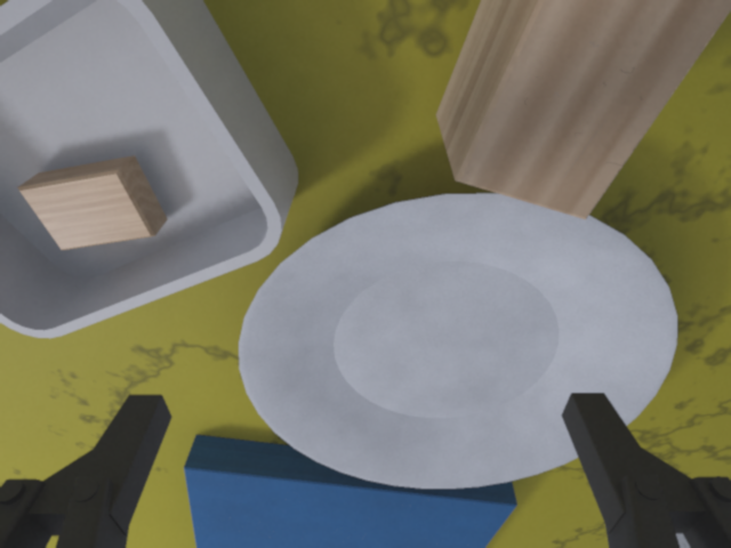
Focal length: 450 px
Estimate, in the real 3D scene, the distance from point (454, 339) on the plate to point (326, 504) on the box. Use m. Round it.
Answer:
0.14 meters.
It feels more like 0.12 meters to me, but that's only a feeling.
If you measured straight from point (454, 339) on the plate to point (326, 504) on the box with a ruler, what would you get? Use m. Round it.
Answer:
0.14 meters.
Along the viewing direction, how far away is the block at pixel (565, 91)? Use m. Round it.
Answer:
0.1 meters.
